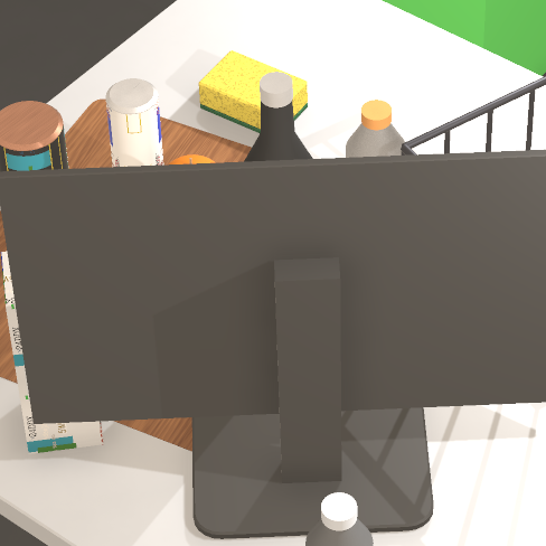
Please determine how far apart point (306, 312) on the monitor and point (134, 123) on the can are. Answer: 0.43 m
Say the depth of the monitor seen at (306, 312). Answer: 1.95 m
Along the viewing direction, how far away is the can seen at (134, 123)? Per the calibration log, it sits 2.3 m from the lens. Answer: 2.3 m
